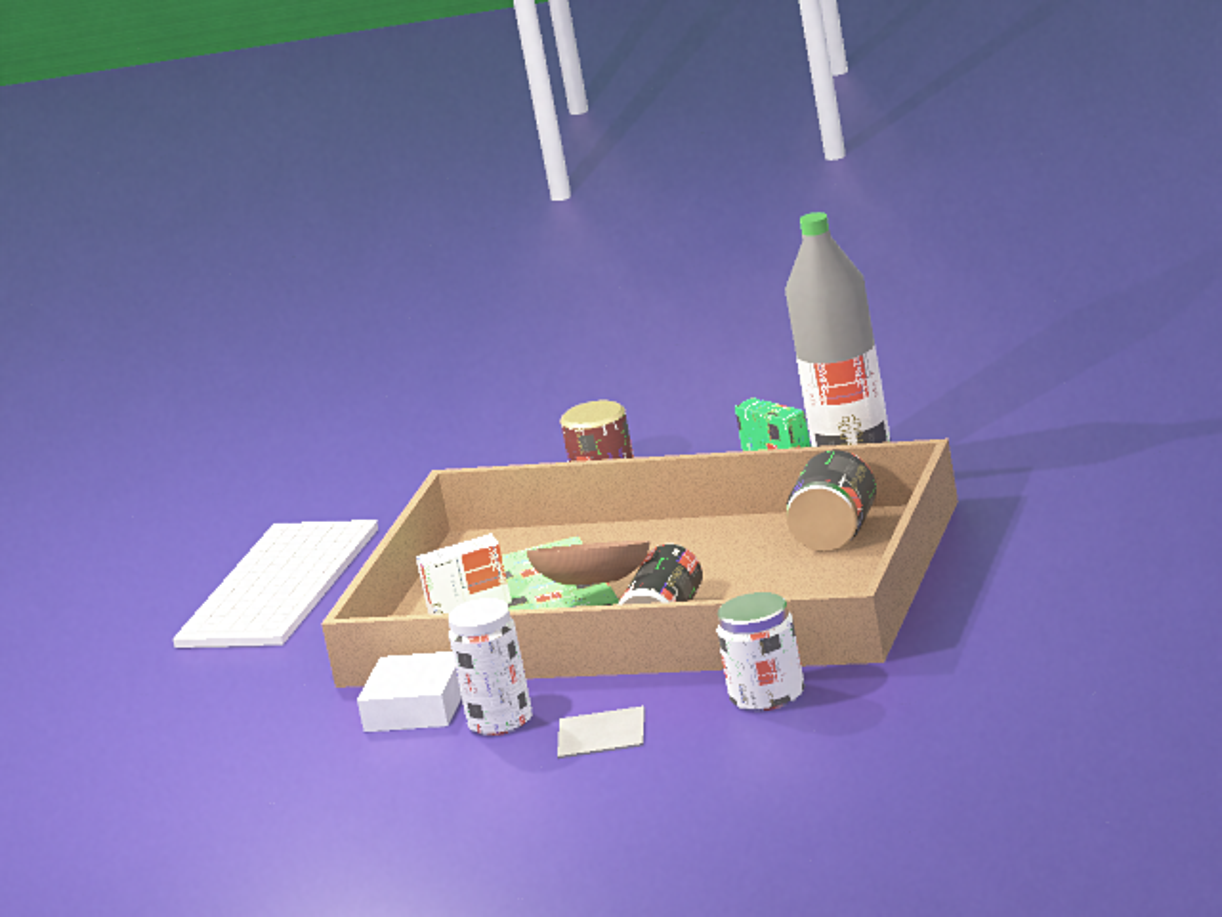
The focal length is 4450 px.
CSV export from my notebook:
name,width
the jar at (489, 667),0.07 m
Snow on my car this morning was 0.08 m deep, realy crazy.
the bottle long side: 0.28 m
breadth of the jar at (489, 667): 0.07 m
